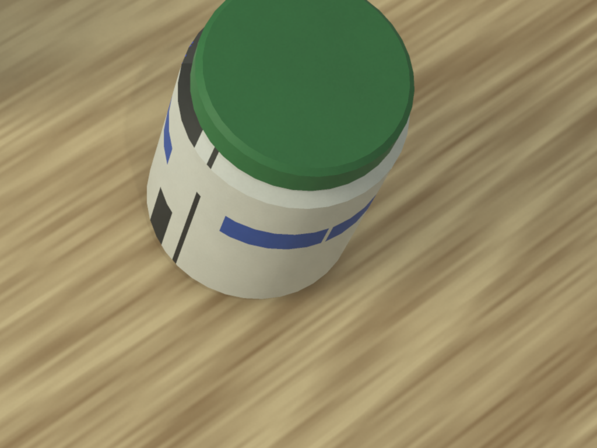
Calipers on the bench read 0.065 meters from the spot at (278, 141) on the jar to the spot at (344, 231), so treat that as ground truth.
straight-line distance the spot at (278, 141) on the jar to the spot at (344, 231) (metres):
0.065
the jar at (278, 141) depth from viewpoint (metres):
0.581
